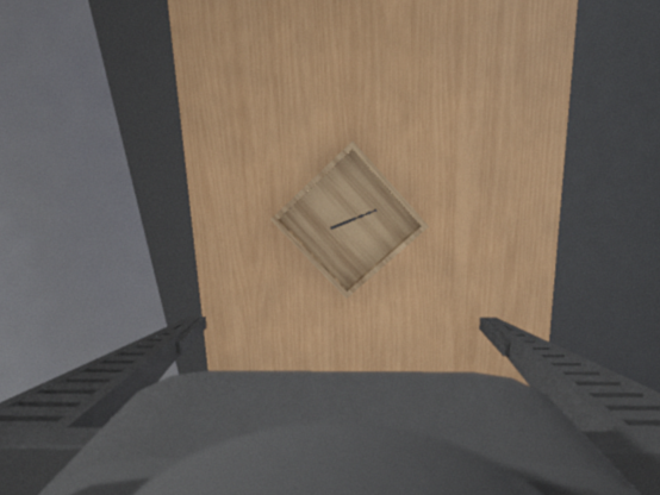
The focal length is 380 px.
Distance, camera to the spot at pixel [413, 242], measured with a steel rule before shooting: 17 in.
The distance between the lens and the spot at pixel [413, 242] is 17 in.
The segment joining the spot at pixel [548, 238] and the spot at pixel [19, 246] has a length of 29.9 in.
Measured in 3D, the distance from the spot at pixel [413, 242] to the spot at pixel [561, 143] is 7.4 in.
